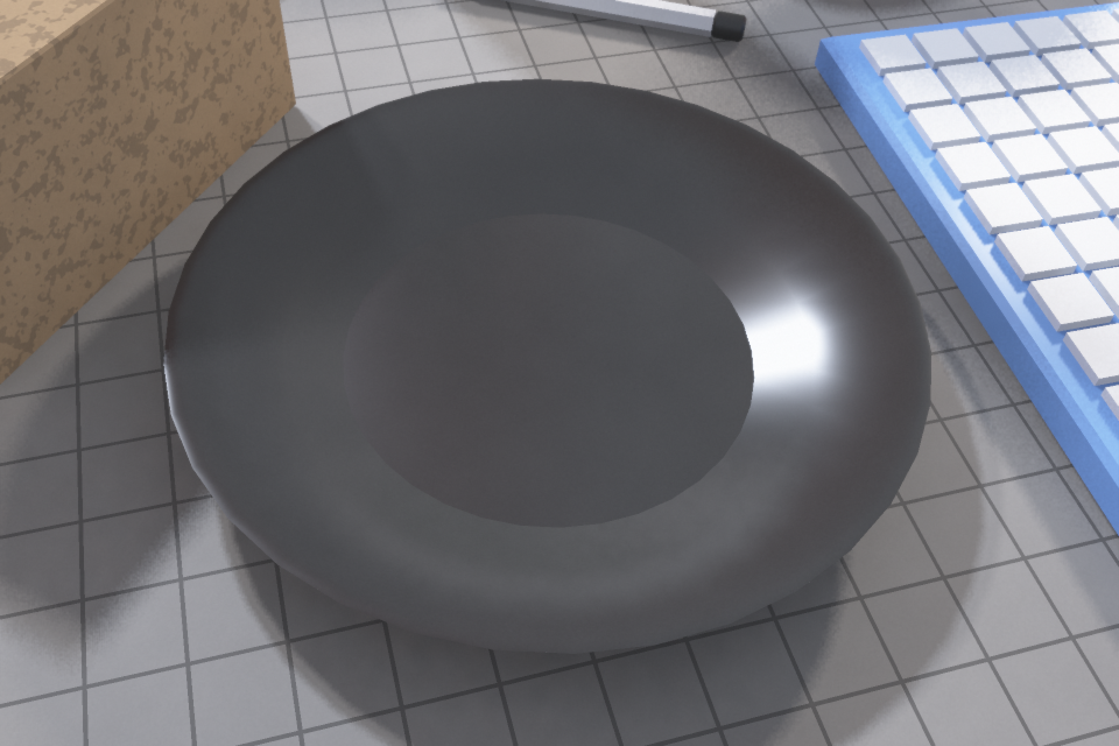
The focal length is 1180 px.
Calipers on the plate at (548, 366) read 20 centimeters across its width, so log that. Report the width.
20 centimeters
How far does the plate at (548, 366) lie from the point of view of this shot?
Around 33.2 centimeters
